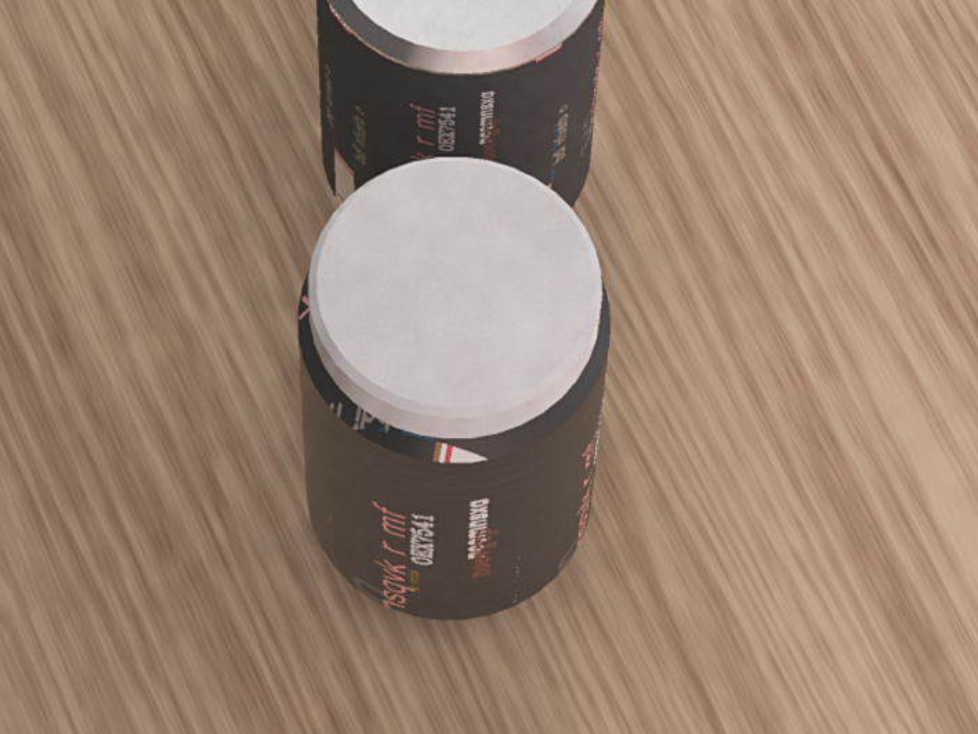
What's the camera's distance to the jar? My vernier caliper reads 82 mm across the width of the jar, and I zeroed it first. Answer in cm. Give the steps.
Actual size = 8.2 cm (your figure)
Edges: (301, 389), (602, 389)
Size in the image = 602 - 301 = 301 px
Focal length ~ 3810 px
Depth = focal length * actual size / size in the image = 3810 * 8.2 / 301 = 103.8 cm
